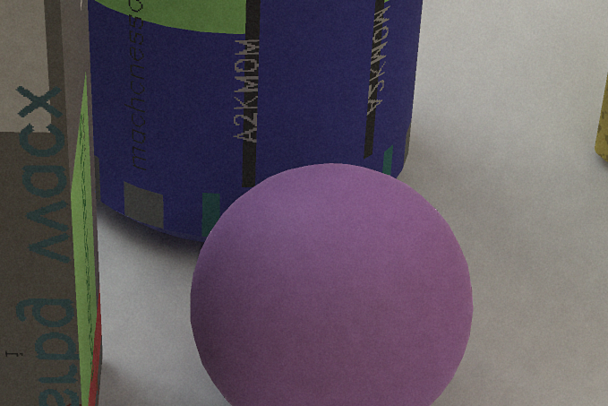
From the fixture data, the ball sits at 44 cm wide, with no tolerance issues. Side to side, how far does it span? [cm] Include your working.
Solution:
44 cm can't be right, so I'll go by the picture.
Depth ≈ 28.1 cm
Opposite edges: (231, 404), (431, 204)
Span in the image = √((431 - 231)² + (404 - 204)²) = 283 px
Focal length ≈ 1800 px
Actual span = depth · span in the image / focal length = 28.1 · 283 / 1800 = 4.4 cm
